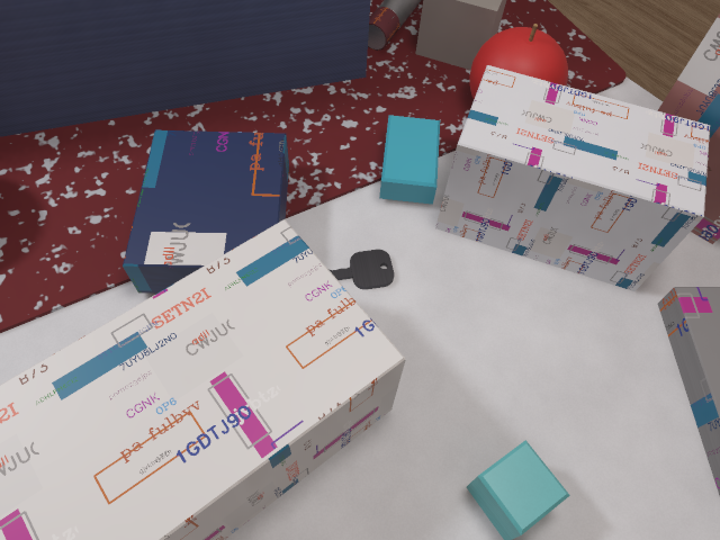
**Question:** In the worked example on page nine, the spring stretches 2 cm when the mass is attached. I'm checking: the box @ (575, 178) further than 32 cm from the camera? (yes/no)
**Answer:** no

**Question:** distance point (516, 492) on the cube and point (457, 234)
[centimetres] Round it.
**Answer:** about 15 cm

